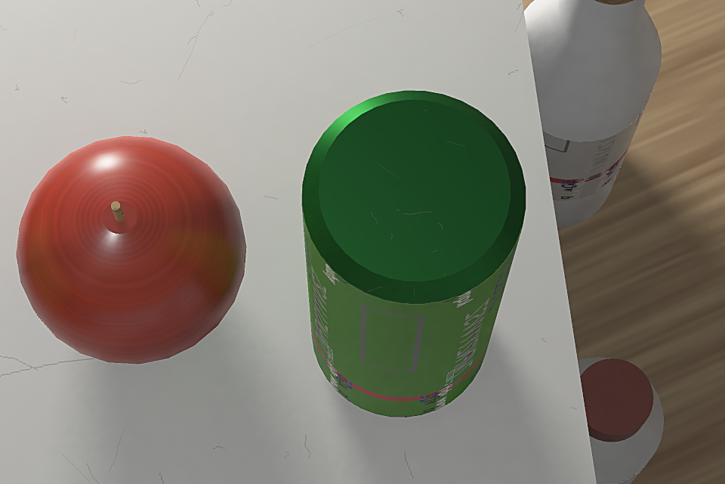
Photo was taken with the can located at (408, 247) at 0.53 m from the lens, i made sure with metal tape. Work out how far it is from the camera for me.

0.53 m.

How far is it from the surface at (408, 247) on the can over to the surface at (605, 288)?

0.541 m.

